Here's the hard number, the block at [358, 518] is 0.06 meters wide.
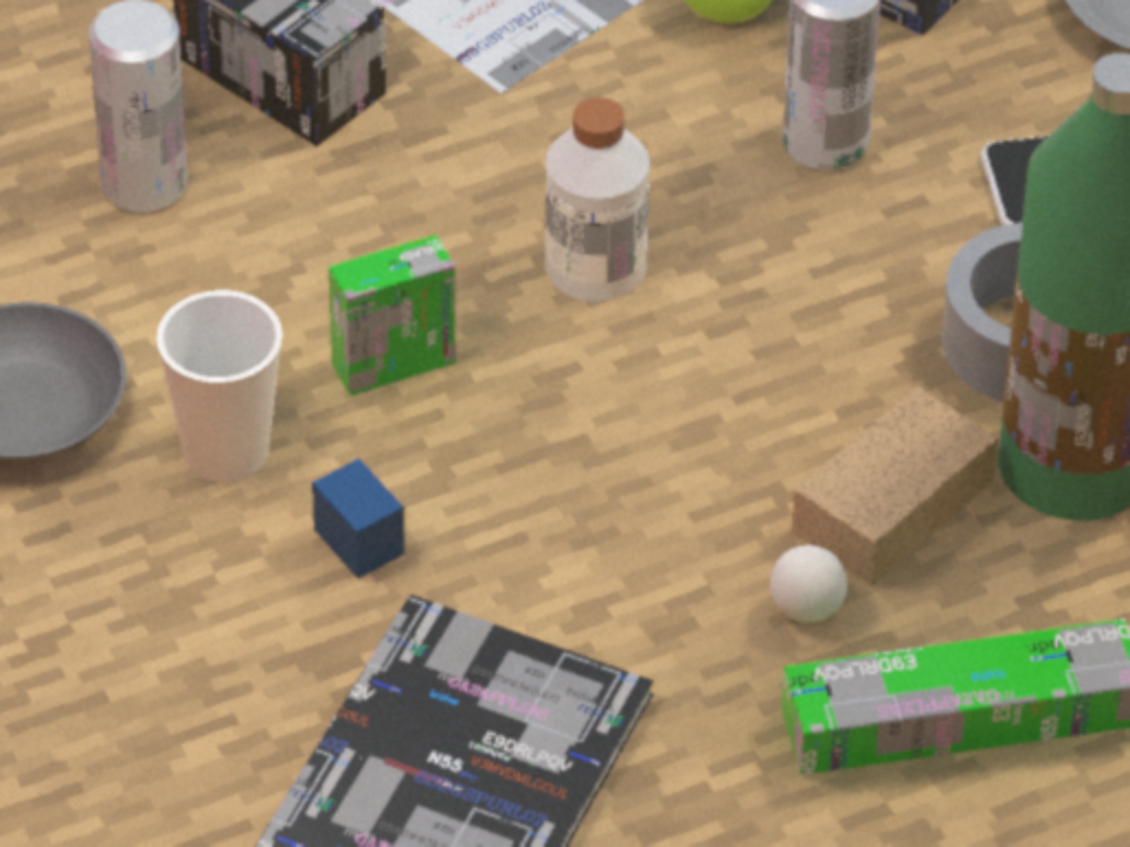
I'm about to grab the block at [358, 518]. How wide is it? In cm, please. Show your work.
Physical span = 6.0 cm, as given
No estimate is needed, so the answer is 6.0 cm.
